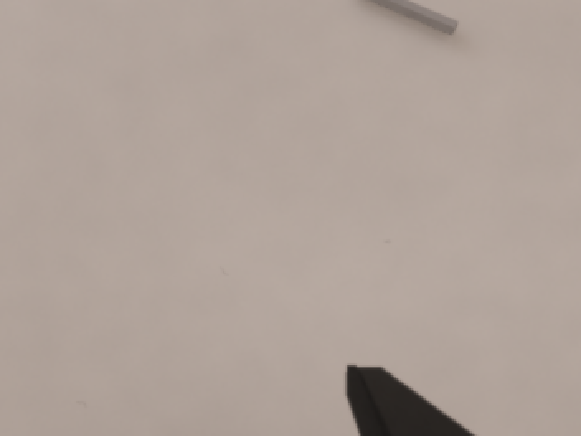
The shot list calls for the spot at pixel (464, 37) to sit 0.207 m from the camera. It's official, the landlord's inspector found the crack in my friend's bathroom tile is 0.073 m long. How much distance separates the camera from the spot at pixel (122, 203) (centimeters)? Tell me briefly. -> About 19.8 cm.
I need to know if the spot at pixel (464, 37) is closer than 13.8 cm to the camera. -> no
